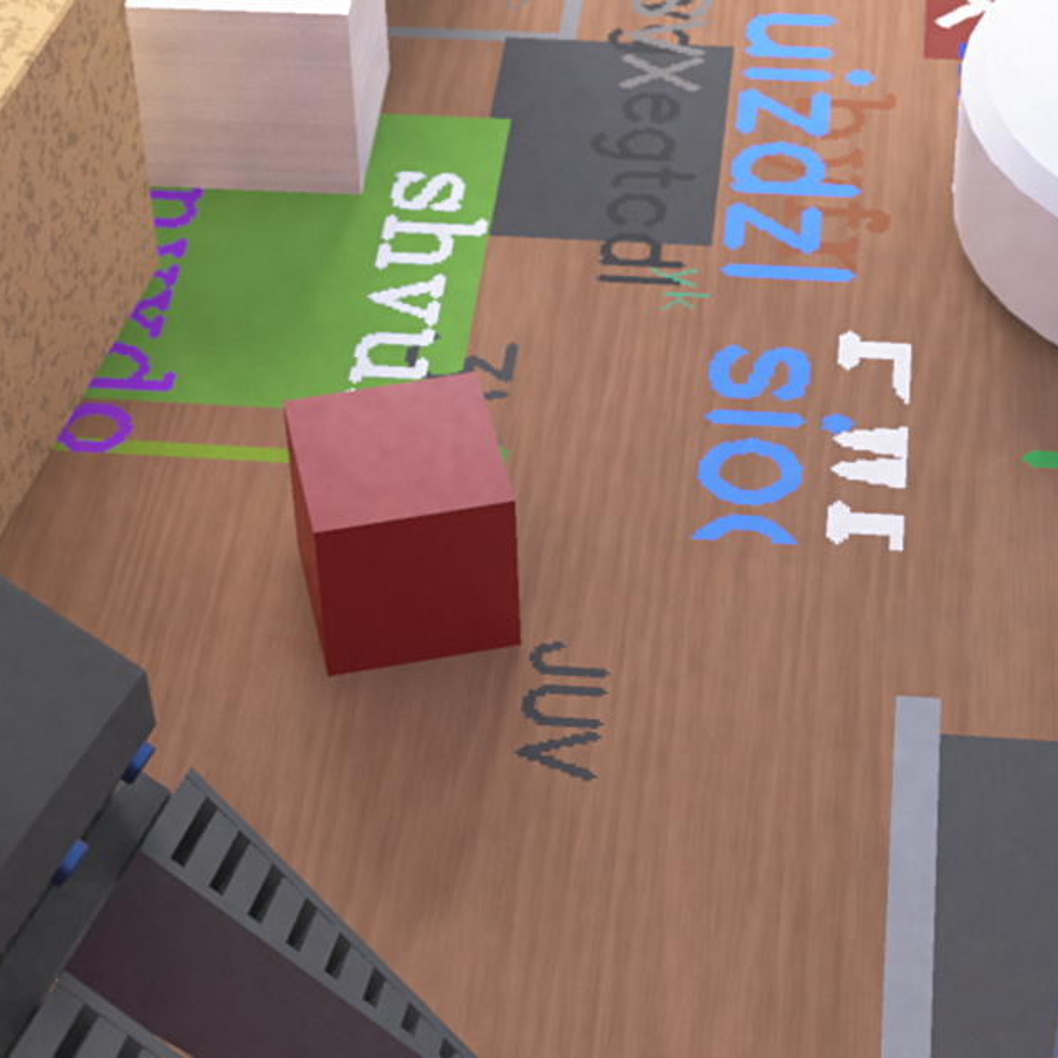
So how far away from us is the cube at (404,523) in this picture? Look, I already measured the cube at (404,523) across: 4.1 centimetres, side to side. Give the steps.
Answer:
Actual size = 4.1 cm, as given
Opposite edges: (298, 540), (514, 506)
Size in pixels = √((514 - 298)² + (540 - 506)²) = 219 px
Focal length ≈ 3340 px
Distance = focal length × actual size / size in pixels = 3340 × 4.1 / 219 = 62.5 cm
